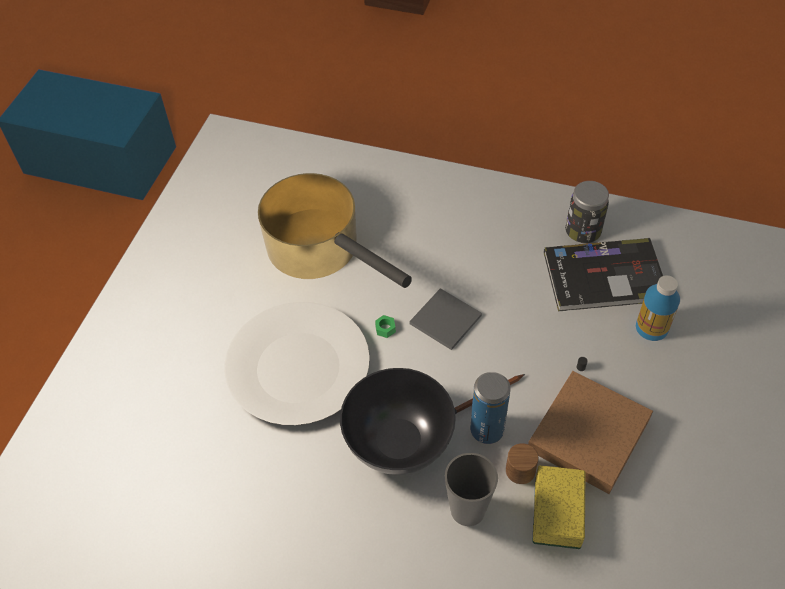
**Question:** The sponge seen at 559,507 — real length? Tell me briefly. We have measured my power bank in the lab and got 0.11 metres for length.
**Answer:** Around 0.11 metres, longest side.

